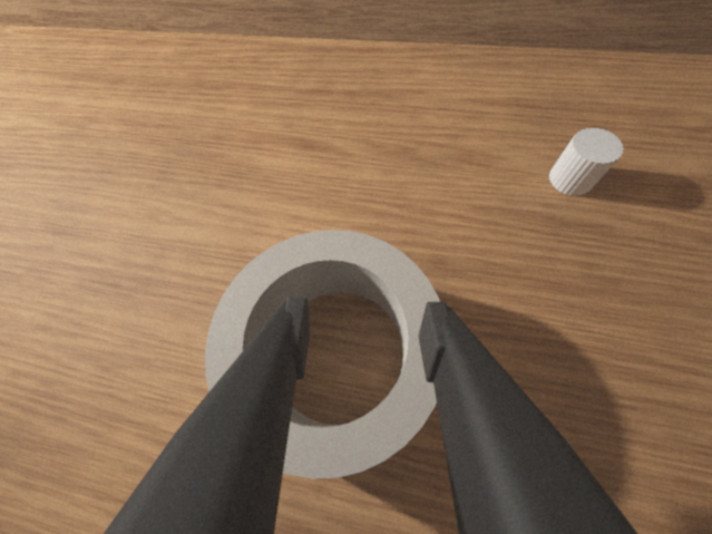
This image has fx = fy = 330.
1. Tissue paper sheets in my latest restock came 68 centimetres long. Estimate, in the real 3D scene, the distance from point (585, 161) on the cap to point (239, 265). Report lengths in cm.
approx. 22.8 centimetres
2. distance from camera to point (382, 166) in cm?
approx. 24.7 centimetres
